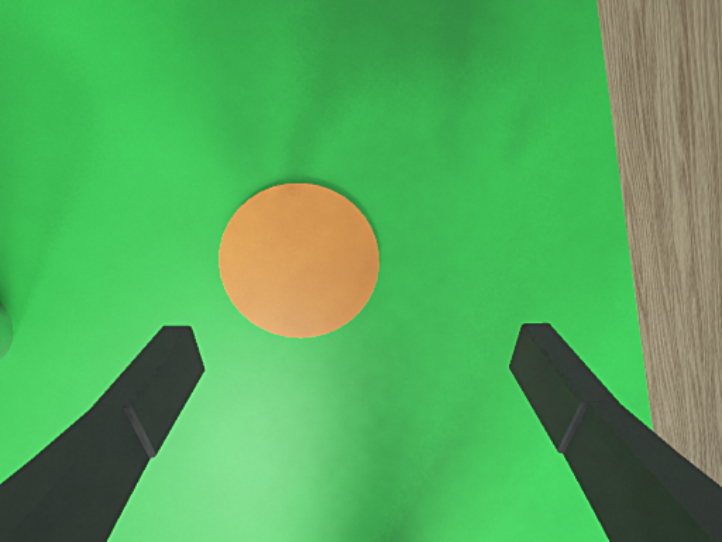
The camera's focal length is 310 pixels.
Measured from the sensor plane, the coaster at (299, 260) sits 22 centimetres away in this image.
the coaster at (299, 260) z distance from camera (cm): 22
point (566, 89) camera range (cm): 23
